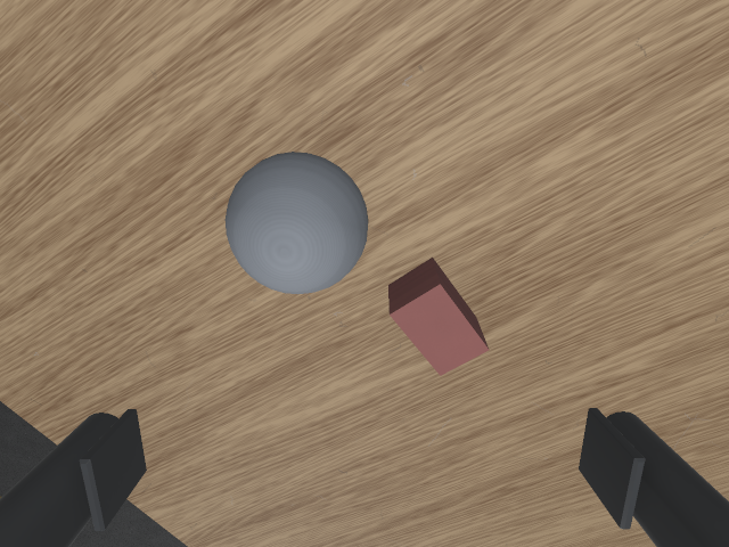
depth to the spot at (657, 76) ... 0.16 m
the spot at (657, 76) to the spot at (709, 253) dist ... 0.09 m
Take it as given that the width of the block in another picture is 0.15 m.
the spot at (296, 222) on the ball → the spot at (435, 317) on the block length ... 0.08 m
